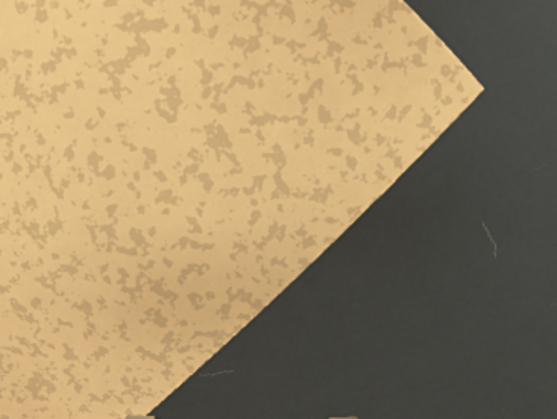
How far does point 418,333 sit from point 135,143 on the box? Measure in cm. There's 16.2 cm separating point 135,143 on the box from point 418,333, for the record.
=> 16.2 cm.
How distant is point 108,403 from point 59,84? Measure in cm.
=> 10.6 cm.
